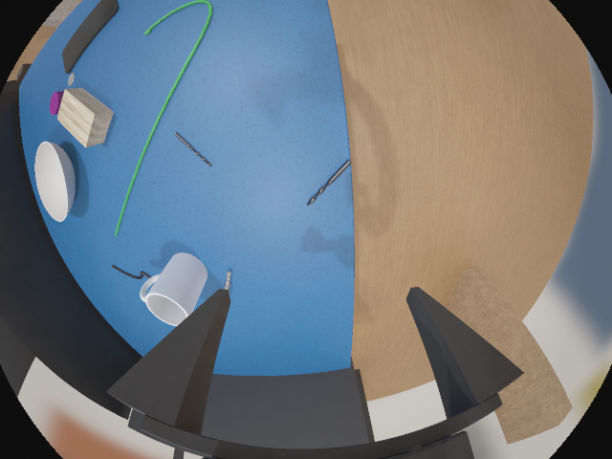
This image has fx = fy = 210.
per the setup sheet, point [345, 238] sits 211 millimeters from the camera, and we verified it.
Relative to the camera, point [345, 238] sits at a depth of 211 millimeters.
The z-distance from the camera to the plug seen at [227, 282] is 224 millimeters.
